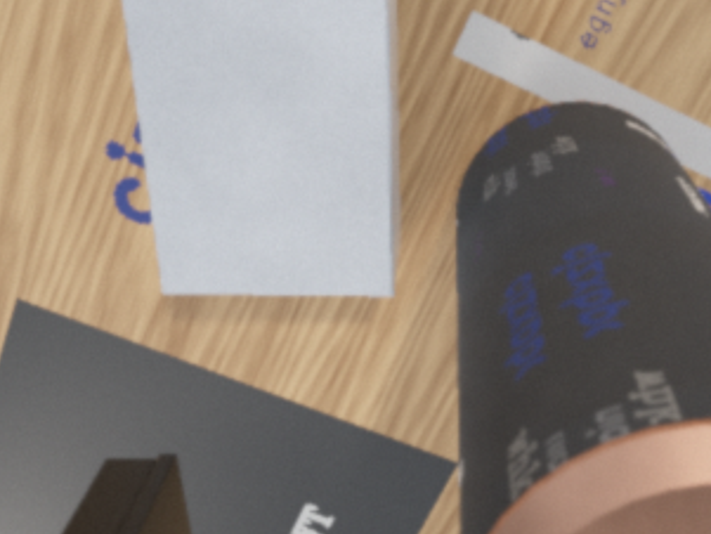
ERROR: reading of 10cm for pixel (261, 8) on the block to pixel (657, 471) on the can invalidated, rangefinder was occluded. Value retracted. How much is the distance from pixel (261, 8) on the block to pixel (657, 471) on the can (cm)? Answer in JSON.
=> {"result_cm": 11.9}
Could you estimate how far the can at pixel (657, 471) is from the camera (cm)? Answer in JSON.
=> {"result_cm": 9}
